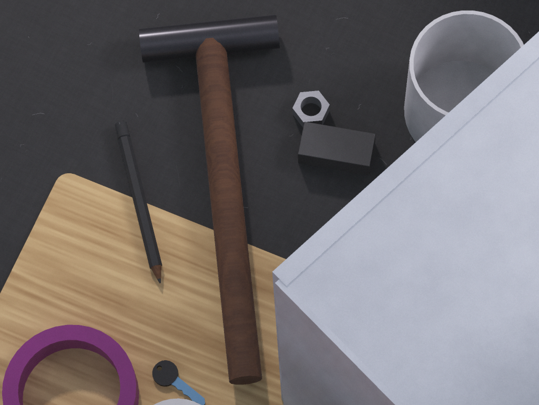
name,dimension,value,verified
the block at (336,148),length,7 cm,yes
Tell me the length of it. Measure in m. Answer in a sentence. The span of the block at (336,148) along its longest direction is 0.07 m.
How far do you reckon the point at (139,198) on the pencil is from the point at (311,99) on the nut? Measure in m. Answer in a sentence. A straight line from the point at (139,198) on the pencil to the point at (311,99) on the nut would be 0.19 m long.
